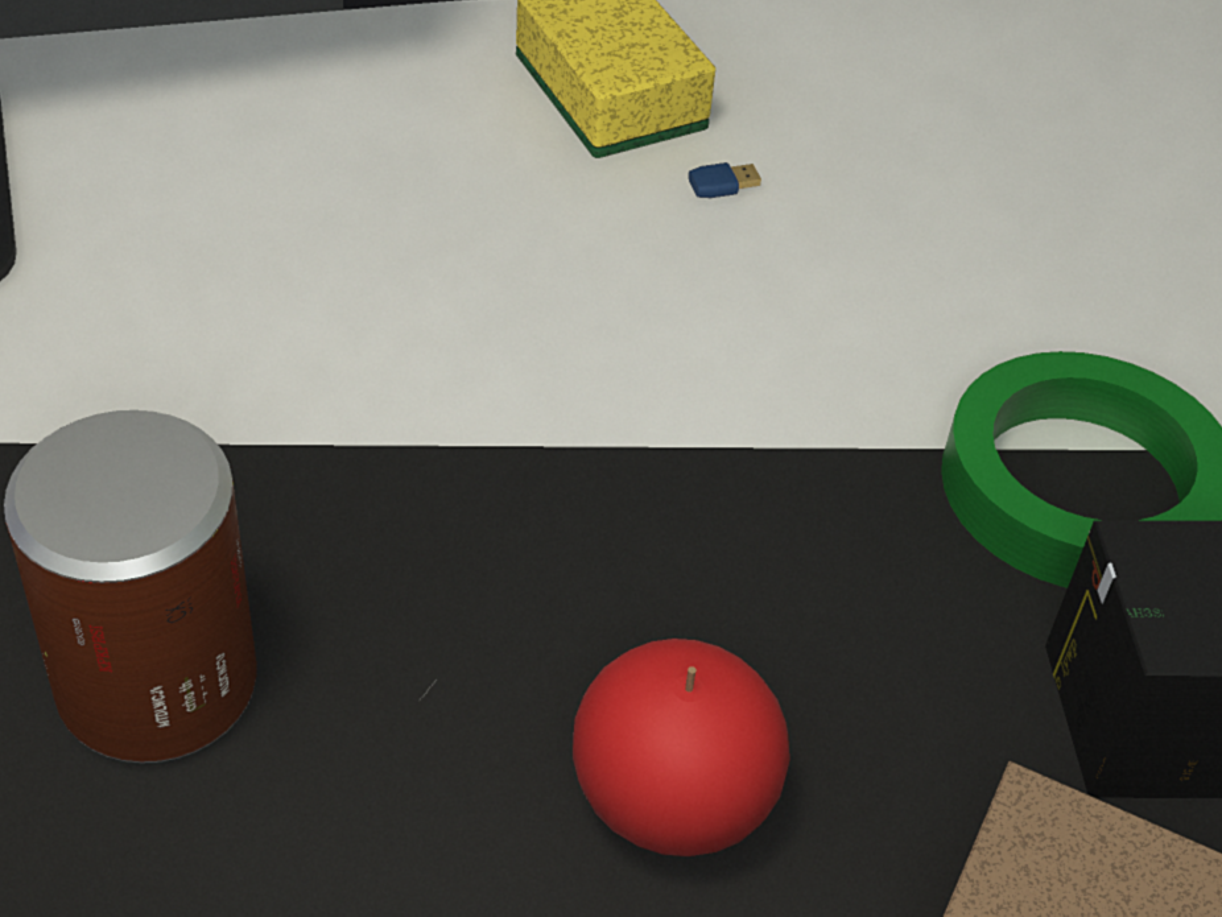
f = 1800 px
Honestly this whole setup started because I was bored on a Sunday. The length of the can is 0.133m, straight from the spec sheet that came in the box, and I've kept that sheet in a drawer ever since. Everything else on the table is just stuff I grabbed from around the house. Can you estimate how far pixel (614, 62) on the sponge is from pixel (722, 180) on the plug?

0.083m

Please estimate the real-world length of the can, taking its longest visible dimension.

It's 0.133m long.

